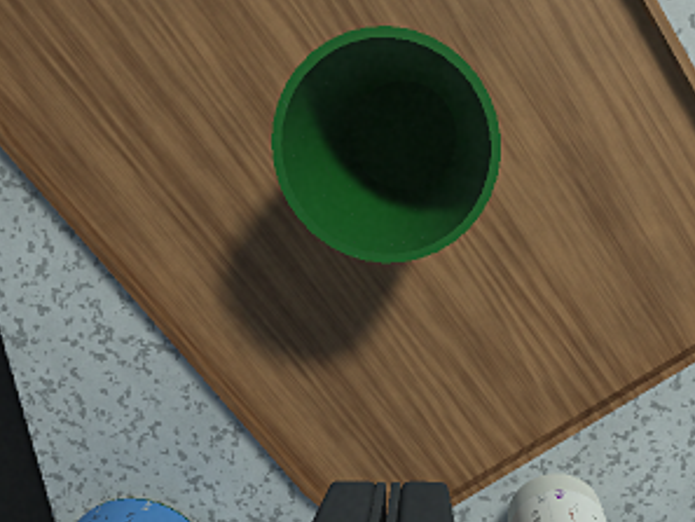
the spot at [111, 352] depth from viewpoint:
0.34 meters
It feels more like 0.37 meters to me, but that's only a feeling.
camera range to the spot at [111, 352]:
0.34 meters
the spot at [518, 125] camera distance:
0.29 meters
